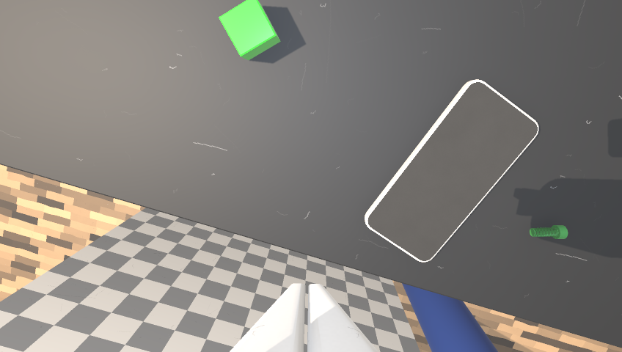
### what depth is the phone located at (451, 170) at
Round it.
~29 centimeters

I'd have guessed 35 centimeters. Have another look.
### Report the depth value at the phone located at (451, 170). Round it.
~29 centimeters

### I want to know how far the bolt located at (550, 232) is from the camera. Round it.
~30 centimeters

